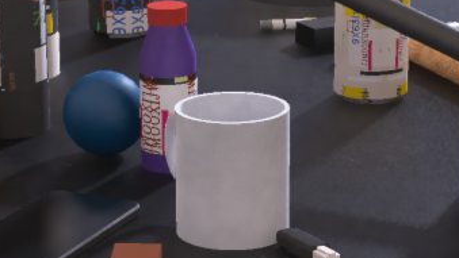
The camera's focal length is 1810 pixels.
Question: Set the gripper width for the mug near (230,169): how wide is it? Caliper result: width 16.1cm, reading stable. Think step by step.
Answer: Actual size = 16.1 cm (your figure)
So the width is 16.1 cm.
